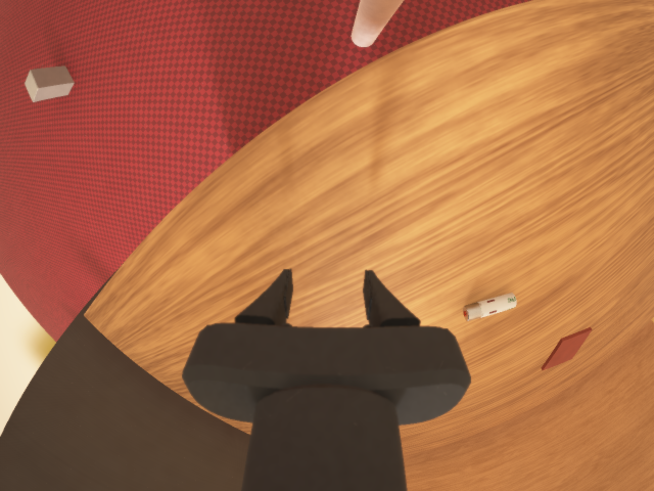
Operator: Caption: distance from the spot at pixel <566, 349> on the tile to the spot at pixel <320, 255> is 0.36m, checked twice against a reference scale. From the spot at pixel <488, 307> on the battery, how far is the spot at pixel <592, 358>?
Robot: 0.389m
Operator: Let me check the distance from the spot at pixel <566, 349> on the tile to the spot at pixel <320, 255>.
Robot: 0.36m
